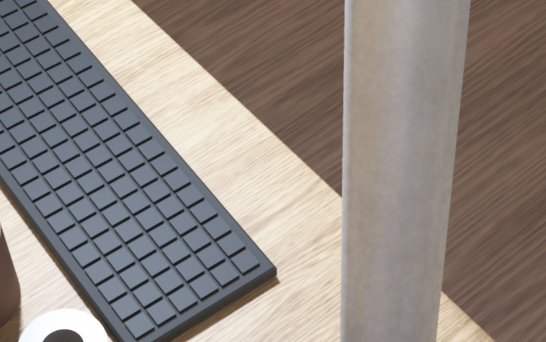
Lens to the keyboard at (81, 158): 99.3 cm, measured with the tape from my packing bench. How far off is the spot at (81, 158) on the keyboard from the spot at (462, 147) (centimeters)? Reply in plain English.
109.6 cm
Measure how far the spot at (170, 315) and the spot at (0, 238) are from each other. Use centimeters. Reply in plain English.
It comes to 13.6 cm.
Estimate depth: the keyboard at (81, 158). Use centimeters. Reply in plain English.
You said it's 99.3 cm.
